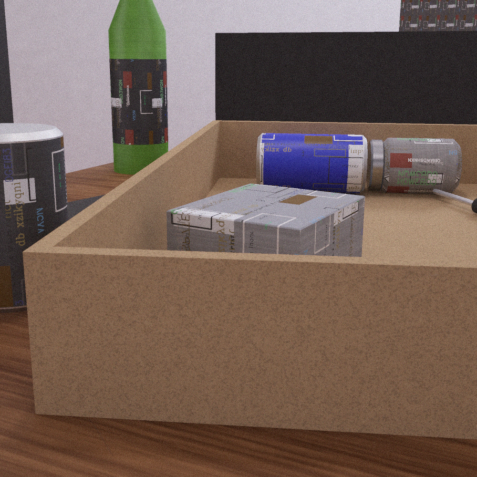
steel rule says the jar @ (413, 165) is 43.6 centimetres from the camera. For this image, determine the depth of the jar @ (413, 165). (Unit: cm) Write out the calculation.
Depth = 43.6 cm (given)
Answer: 43.6 cm
